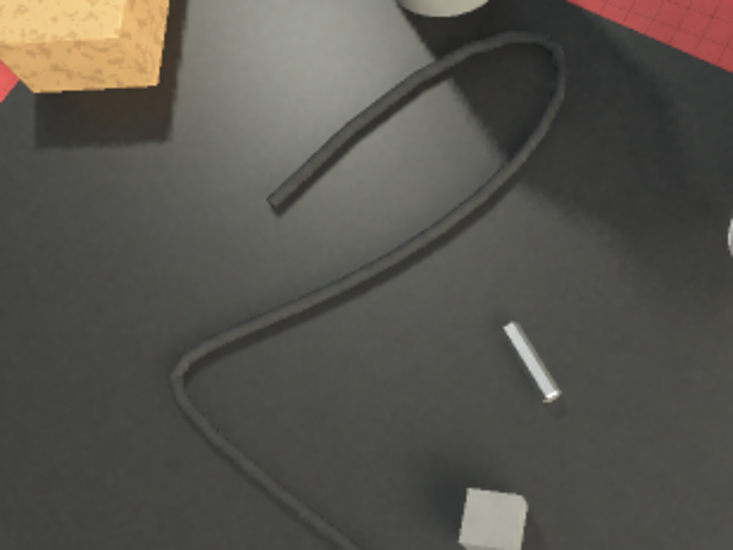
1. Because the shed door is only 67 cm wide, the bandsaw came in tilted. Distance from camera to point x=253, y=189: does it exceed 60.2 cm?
No
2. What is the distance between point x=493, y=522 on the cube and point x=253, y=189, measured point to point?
16.3 cm
